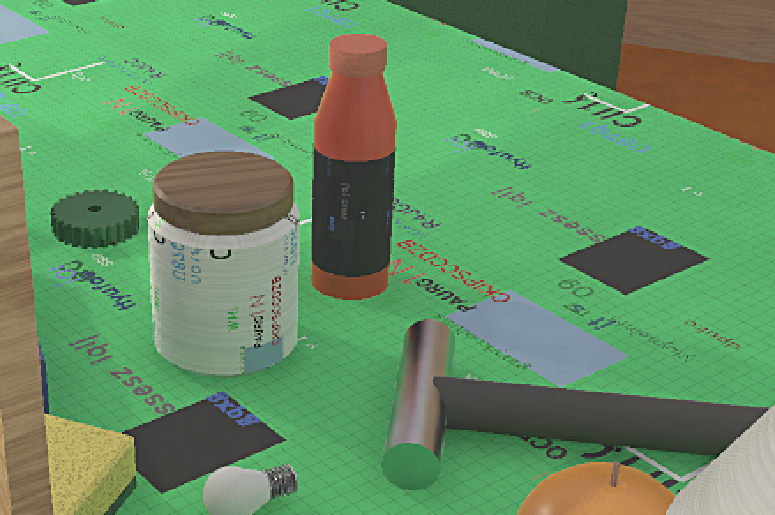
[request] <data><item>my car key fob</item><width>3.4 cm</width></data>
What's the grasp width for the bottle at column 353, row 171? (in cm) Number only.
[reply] 4.4
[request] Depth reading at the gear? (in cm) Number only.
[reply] 88.6
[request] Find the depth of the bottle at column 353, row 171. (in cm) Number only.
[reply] 78.4
